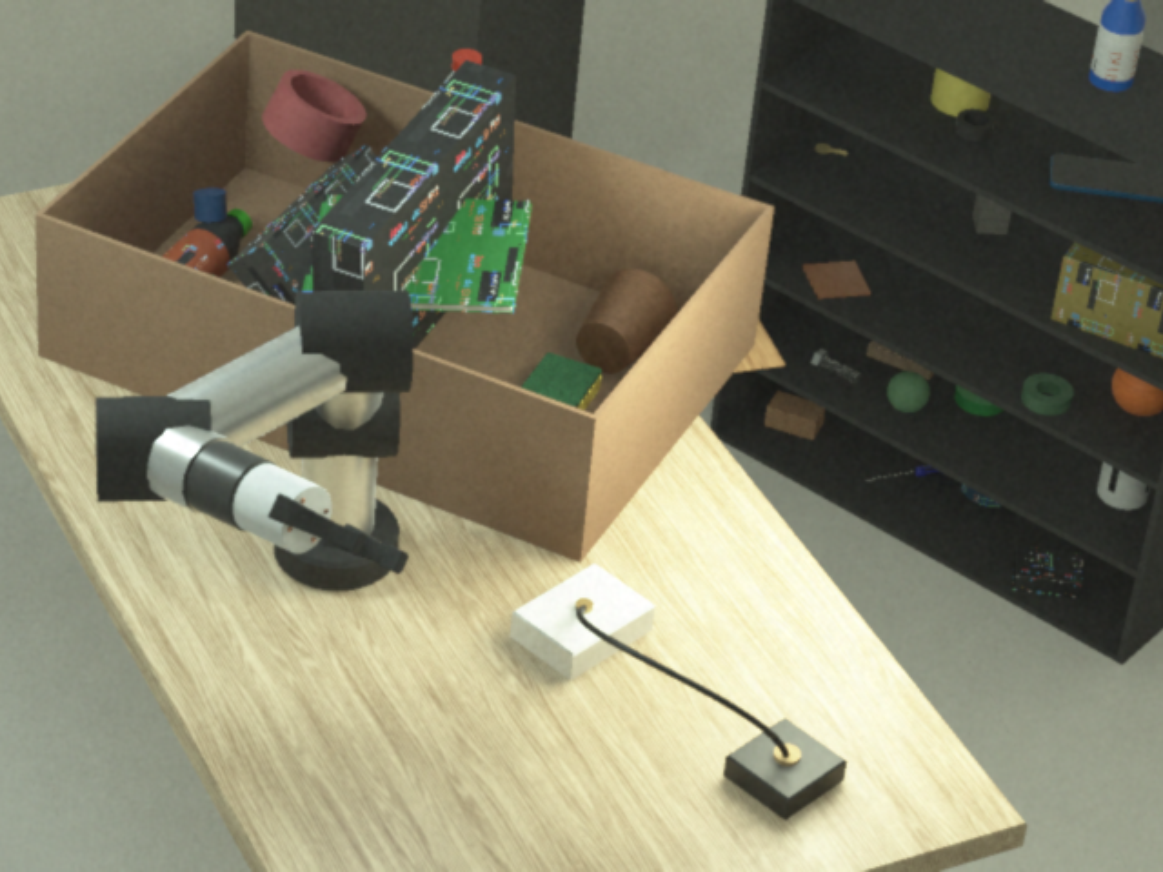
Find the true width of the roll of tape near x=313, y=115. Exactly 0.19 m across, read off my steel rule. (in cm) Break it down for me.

Physical span = 19.0 cm (given)
There's nothing to calculate: the width is 19.0 cm.
